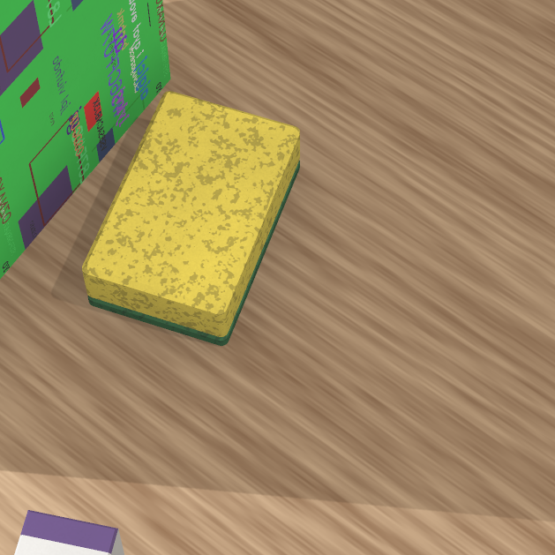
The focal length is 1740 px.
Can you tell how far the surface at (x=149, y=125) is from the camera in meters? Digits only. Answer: 0.666
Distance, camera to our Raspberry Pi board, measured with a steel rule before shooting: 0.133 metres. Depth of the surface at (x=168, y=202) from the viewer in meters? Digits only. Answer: 0.647
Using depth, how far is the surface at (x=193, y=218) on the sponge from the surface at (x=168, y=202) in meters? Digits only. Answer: 0.012
